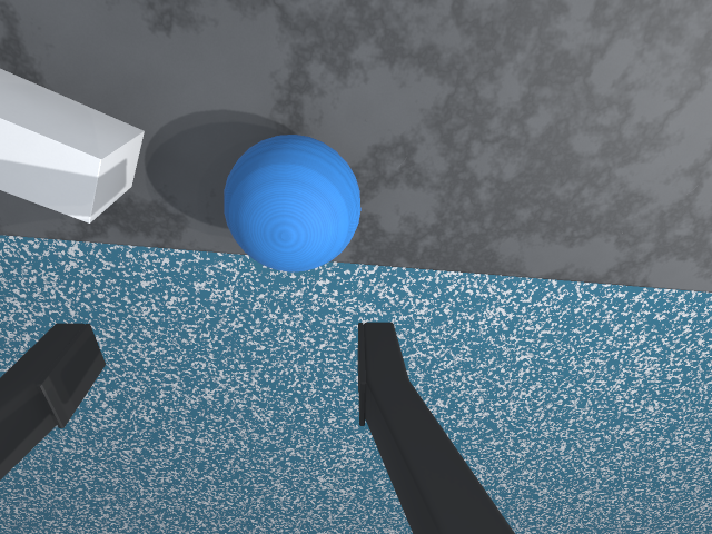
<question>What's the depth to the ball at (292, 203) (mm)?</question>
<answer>Approximately 184 millimeters</answer>
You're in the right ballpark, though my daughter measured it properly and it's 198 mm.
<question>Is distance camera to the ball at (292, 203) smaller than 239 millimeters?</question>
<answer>Yep</answer>
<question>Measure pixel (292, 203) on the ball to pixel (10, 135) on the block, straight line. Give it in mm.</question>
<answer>Approximately 131 millimeters</answer>
